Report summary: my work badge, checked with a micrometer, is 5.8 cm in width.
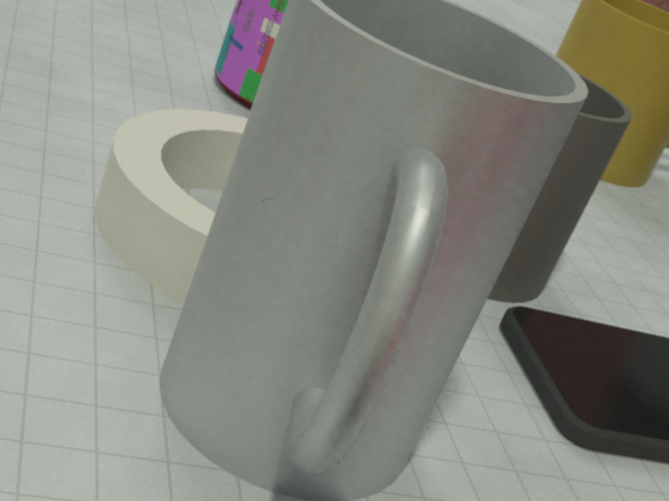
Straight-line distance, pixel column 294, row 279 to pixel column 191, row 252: 8.3 cm.
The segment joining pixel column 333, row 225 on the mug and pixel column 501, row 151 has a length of 3.9 cm.
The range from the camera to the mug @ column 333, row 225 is 22.8 cm.
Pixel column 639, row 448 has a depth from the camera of 32.9 cm.
